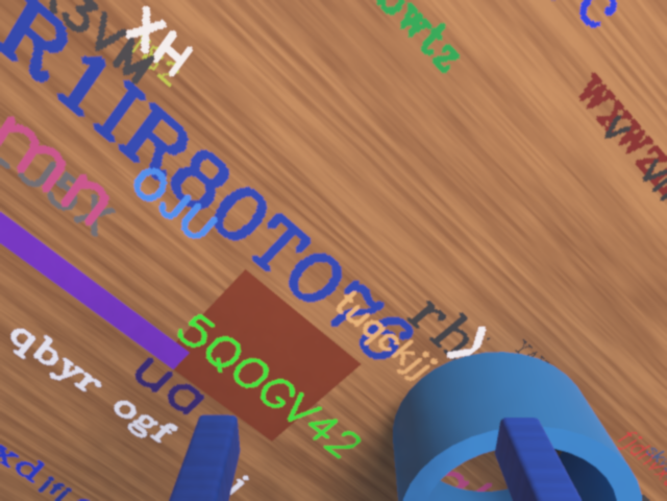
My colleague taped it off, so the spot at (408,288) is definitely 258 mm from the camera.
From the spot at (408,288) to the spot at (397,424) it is 81 mm.
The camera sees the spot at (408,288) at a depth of 258 mm.
